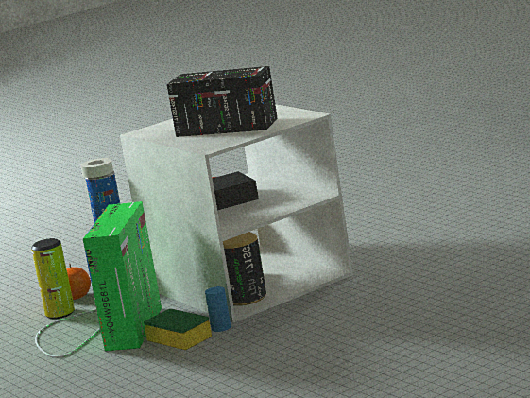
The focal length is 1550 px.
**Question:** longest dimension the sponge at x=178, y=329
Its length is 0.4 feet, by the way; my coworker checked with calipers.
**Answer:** 0.4 feet

